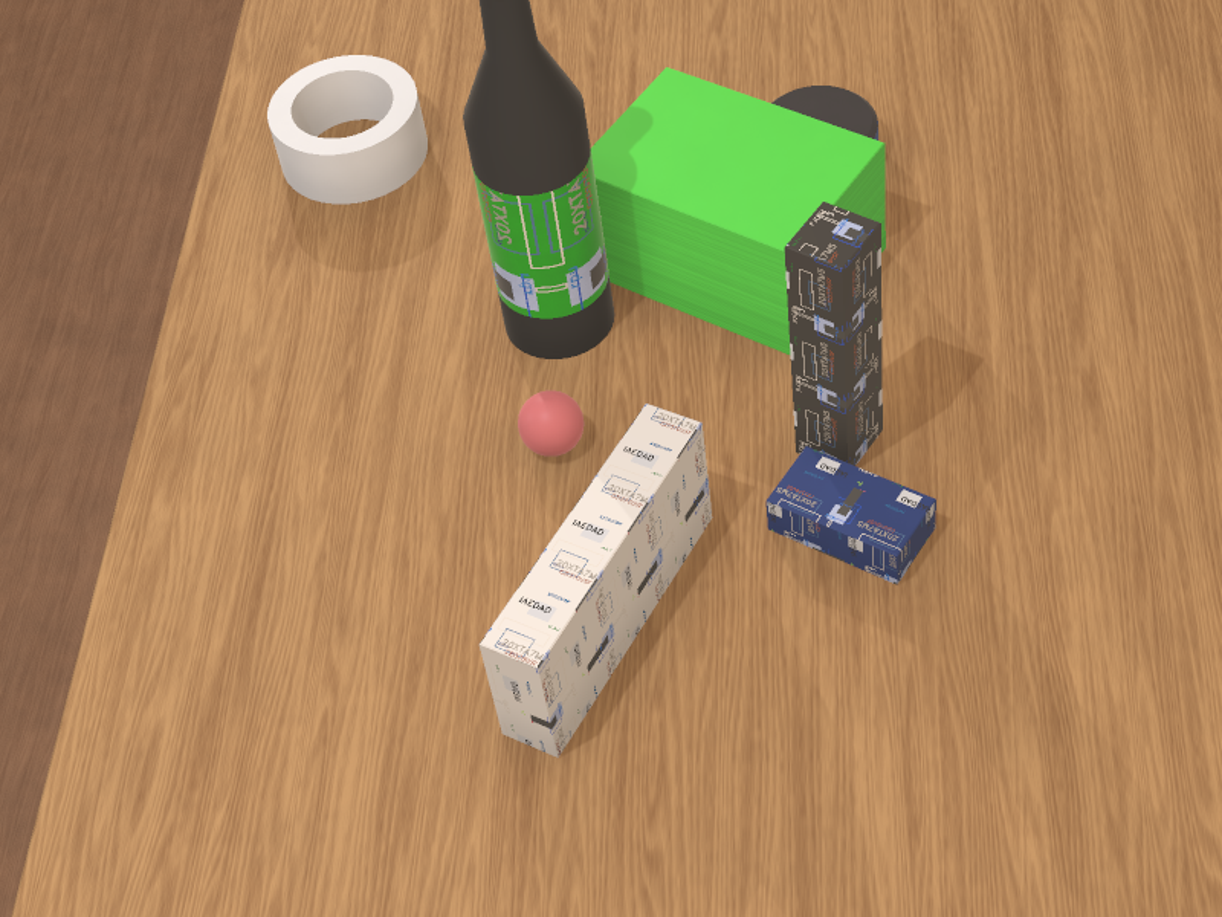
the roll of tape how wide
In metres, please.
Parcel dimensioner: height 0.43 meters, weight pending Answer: Around 0.11 meters across.
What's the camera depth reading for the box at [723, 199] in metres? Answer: Roughly 1.37 meters.
